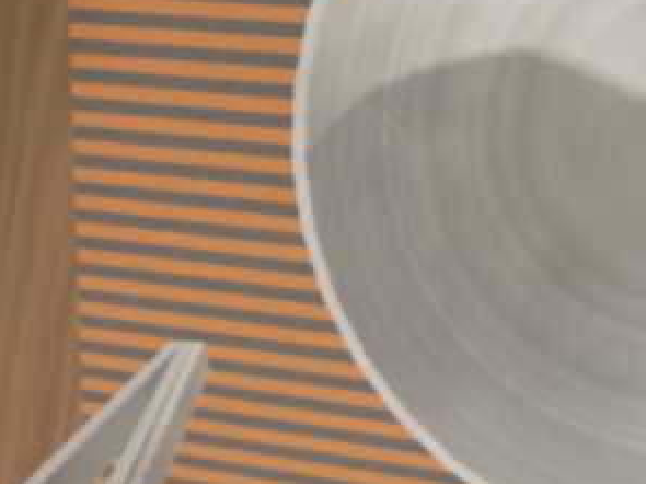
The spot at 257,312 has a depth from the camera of 26.7 cm.
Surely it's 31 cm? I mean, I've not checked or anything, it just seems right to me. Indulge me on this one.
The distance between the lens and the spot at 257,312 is 26.7 cm.
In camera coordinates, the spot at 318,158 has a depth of 18.5 cm.
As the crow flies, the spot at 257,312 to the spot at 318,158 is 9.5 cm.
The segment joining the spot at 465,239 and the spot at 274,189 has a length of 6.8 cm.
